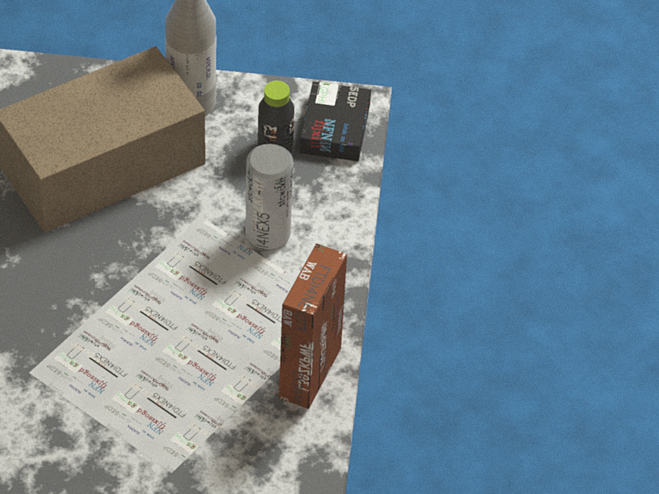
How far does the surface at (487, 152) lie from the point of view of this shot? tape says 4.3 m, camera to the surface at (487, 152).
4.3 m
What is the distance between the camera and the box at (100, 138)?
approximately 3.02 m
